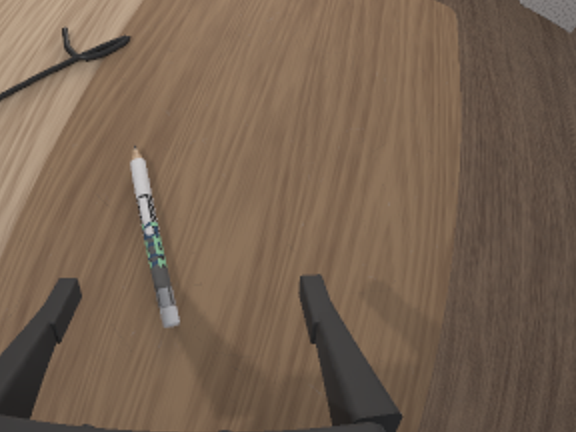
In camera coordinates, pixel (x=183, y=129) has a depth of 255 millimetres.
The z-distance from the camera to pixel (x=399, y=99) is 298 millimetres.
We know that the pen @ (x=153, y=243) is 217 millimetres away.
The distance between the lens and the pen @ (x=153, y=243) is 217 millimetres.
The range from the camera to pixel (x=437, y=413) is 967 millimetres.
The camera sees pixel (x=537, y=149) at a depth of 1357 millimetres.
